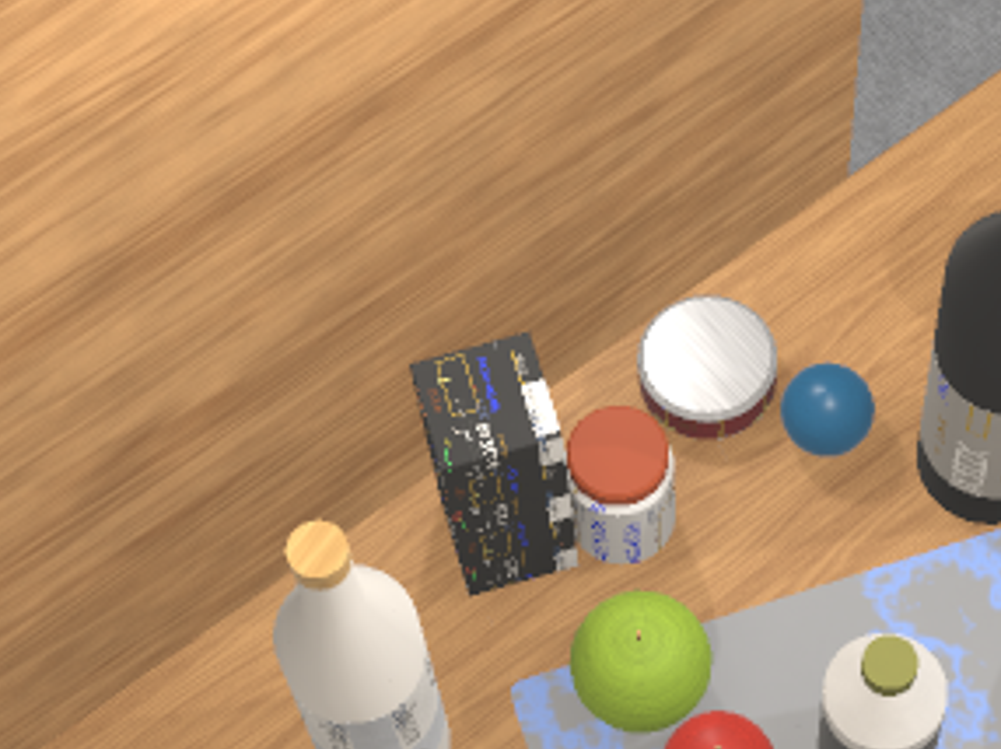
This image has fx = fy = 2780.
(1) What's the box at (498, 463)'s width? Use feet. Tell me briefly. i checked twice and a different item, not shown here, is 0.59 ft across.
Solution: In reality, the box at (498, 463) is 0.2 ft wide.
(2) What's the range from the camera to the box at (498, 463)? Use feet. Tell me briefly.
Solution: The scene depth at the box at (498, 463) is 4.9 ft.
